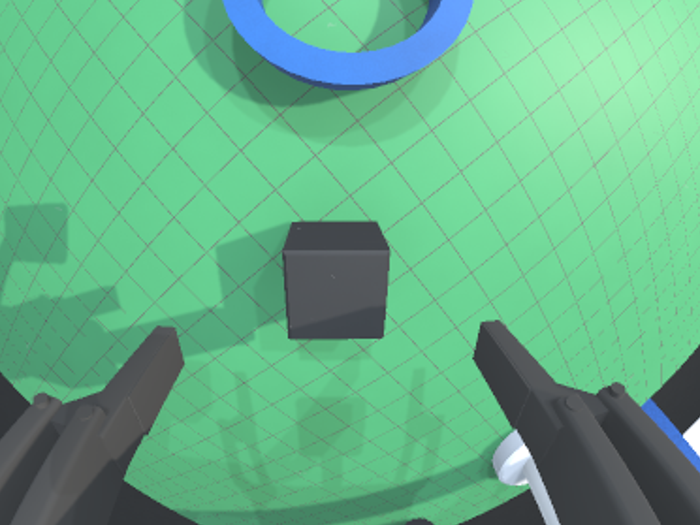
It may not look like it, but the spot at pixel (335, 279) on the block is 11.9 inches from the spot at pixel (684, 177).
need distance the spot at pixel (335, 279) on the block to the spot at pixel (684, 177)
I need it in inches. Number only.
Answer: 11.9
